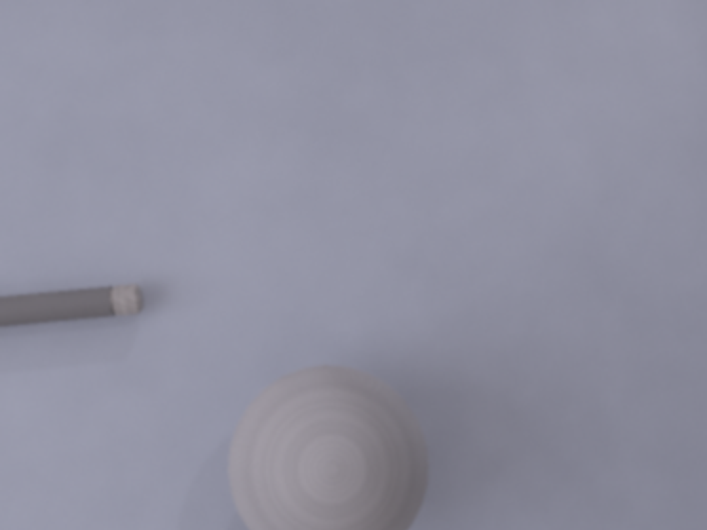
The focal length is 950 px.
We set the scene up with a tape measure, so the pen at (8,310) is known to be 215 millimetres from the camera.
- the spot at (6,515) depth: 214 millimetres
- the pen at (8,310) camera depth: 215 millimetres
